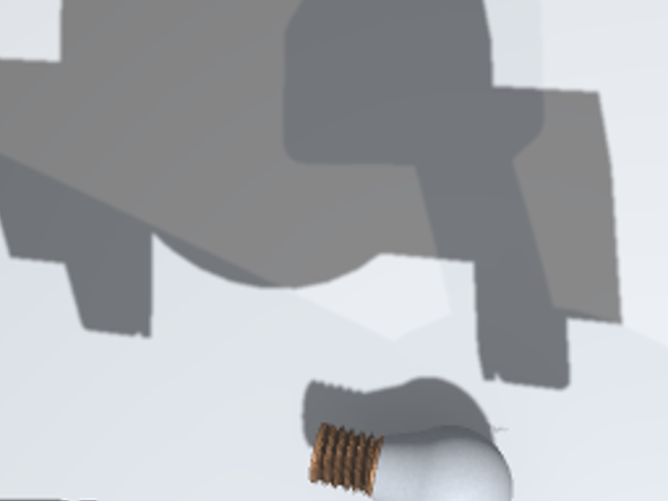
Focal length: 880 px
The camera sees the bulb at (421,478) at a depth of 0.155 m.
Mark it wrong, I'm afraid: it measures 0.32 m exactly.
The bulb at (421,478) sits 0.32 m from the camera.
